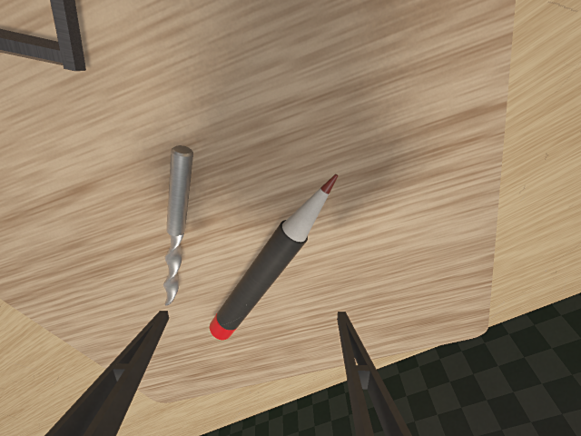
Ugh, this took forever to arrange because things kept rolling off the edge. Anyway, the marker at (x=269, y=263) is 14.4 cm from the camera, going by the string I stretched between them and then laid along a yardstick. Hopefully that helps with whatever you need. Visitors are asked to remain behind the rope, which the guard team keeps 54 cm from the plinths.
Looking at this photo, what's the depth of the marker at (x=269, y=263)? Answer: 14.4 cm
